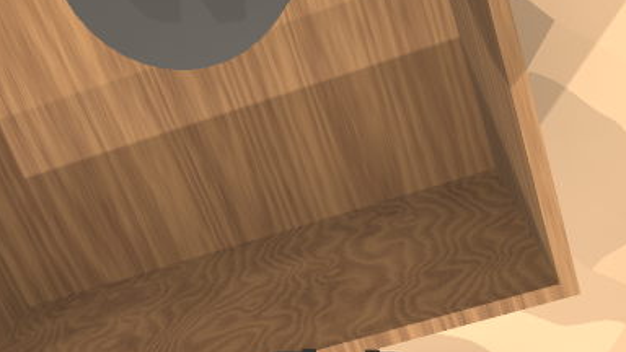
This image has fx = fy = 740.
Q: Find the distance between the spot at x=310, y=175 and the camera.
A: 22.3 cm
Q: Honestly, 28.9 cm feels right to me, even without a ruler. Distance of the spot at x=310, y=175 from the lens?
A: 22.3 cm
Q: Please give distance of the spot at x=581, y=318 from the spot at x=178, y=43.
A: 15.7 cm
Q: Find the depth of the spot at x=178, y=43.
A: 16.8 cm
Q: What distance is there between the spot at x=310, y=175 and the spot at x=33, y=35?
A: 8.8 cm
